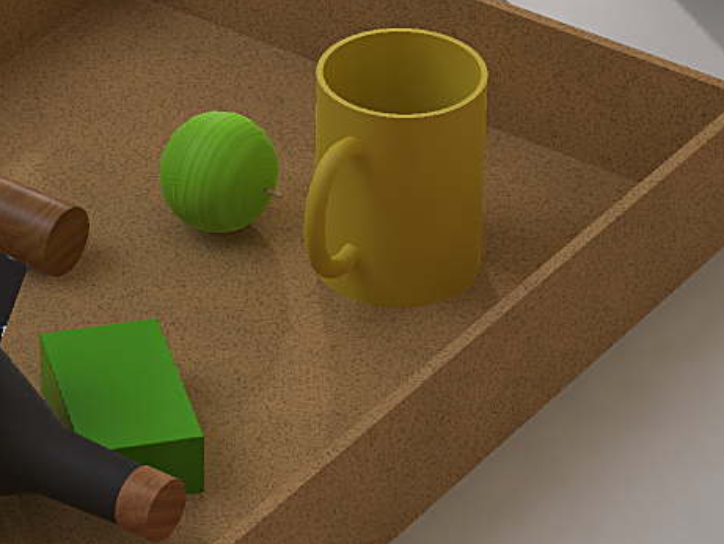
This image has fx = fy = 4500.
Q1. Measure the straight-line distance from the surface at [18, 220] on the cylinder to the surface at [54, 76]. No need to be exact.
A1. Around 0.2 m

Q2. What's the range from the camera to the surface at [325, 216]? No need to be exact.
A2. Around 2.1 m

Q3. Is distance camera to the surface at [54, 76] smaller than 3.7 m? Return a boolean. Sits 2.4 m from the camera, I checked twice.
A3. True

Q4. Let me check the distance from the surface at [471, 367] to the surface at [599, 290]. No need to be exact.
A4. Around 0.1 m

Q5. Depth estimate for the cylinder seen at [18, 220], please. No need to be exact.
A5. Around 2.2 m

